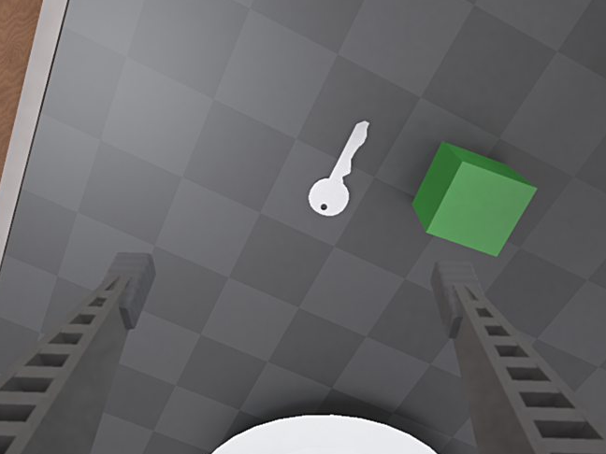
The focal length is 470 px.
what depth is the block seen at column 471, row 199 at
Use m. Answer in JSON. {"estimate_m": 0.21}
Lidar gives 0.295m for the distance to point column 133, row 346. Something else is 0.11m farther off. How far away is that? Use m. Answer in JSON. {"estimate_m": 0.405}
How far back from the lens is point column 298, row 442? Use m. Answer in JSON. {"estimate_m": 0.311}
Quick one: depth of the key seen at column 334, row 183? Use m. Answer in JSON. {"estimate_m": 0.244}
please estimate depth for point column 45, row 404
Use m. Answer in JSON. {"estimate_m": 0.077}
